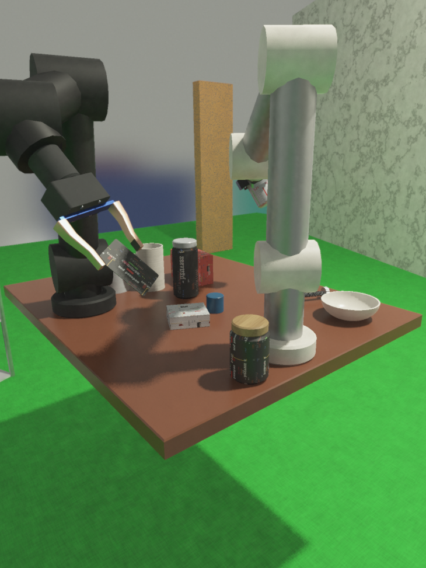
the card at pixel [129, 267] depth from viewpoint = 61.4 cm
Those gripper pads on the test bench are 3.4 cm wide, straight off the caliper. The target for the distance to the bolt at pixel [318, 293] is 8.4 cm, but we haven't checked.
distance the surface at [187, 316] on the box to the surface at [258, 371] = 24.6 cm
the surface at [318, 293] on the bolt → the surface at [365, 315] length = 16.5 cm
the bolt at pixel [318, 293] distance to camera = 97.4 cm
